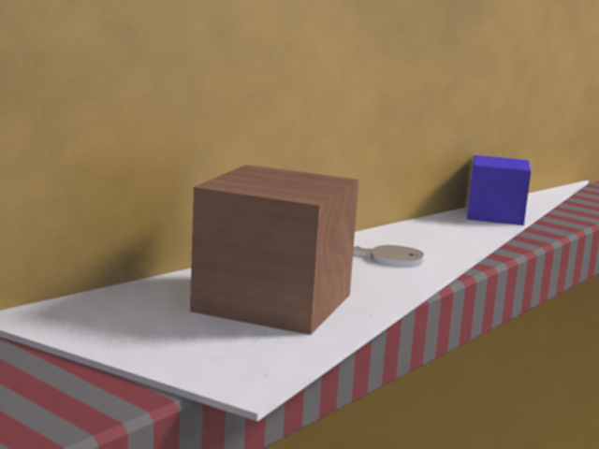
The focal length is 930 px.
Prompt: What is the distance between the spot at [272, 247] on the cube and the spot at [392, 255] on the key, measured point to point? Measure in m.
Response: Close to 0.091 m.

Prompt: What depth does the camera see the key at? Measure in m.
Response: Close to 0.362 m.

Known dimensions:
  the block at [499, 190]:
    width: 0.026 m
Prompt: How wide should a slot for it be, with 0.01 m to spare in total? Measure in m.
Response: Going by the figure you gave, it's 0.036 m.

